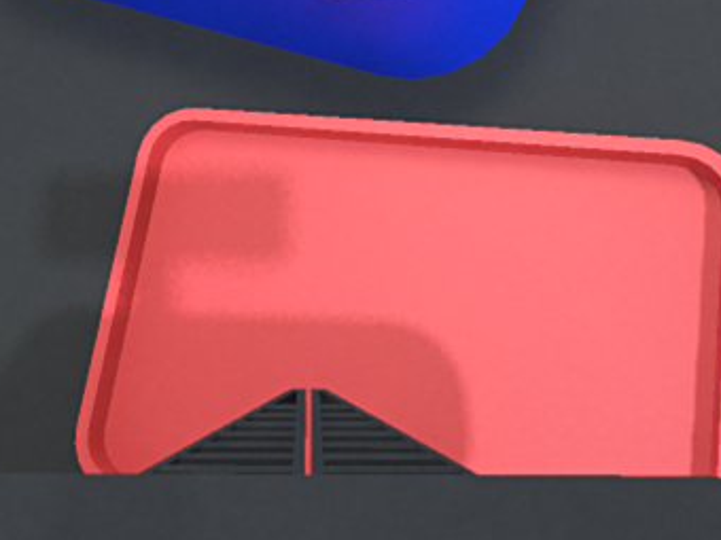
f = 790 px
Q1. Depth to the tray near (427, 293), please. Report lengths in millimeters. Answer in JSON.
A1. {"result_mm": 234}

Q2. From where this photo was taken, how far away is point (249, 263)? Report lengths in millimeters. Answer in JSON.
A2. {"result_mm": 247}

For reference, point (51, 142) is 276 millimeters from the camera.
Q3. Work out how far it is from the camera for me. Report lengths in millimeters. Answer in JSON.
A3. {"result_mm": 276}

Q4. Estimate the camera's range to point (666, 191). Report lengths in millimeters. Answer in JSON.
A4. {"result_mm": 226}

